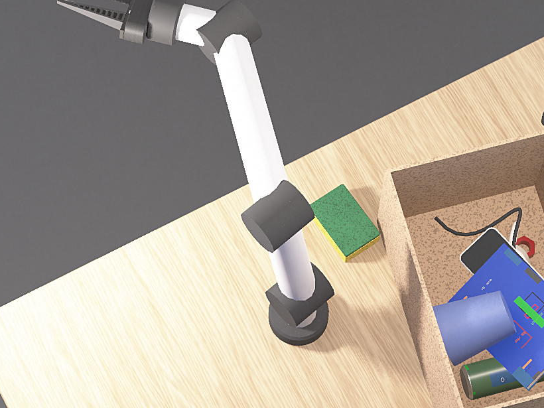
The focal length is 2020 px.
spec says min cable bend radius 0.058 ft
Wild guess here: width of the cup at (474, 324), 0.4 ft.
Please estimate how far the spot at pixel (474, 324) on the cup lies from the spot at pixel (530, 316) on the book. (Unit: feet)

Estimated: 0.3 ft.

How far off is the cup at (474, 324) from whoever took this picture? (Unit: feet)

Estimated at 9.3 ft.

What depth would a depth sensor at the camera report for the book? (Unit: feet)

Its depth is about 9.5 ft.

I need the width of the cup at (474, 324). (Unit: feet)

Roughly 0.3 ft.

